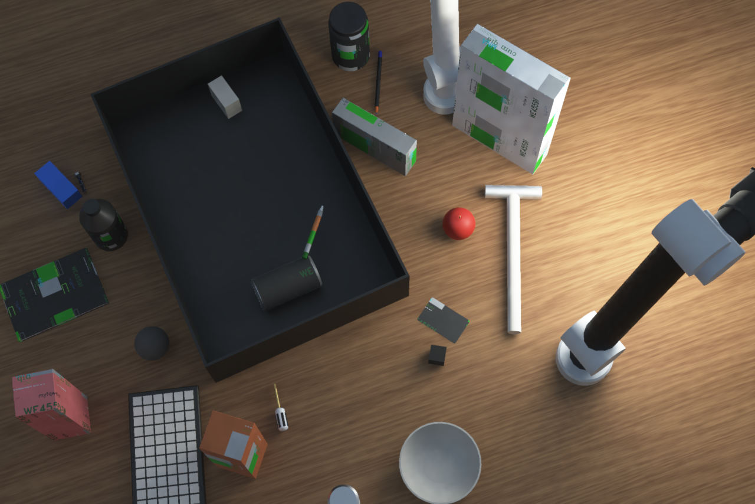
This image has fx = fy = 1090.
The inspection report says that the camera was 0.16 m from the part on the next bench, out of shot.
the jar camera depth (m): 2.13
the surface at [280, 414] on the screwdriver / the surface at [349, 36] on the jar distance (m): 0.74
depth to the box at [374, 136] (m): 2.1
